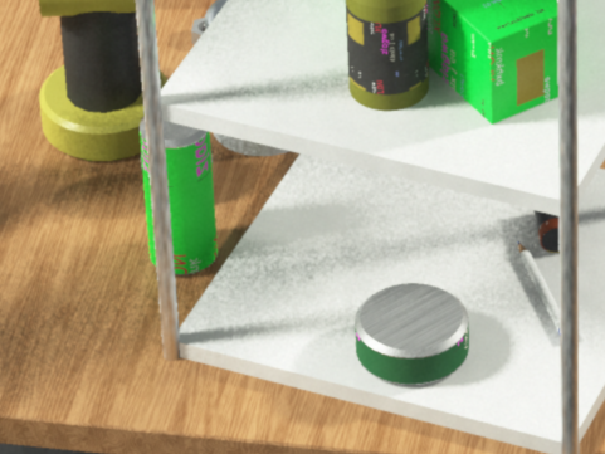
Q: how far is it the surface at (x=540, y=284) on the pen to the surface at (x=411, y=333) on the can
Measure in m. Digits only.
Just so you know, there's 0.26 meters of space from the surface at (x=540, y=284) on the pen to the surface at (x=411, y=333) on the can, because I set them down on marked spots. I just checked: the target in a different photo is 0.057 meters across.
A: 0.26
